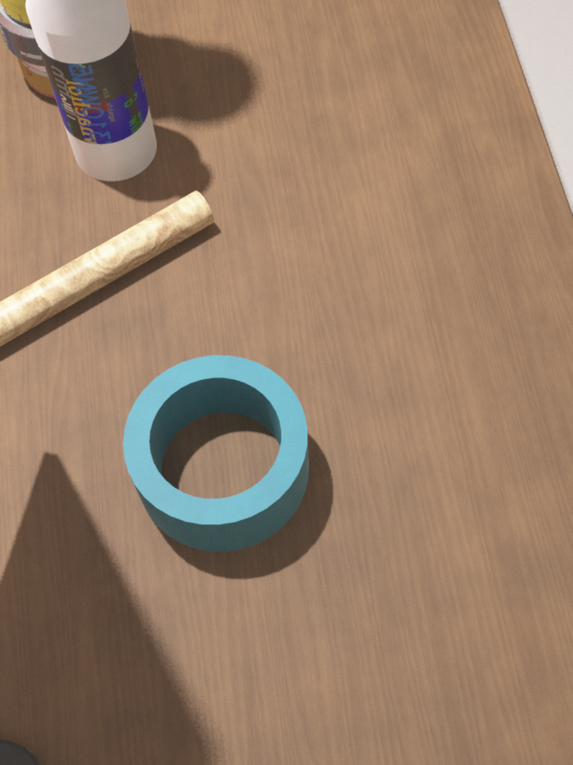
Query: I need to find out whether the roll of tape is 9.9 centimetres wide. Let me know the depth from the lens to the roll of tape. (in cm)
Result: 62.9 cm
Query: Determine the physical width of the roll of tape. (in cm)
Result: 10.5 cm
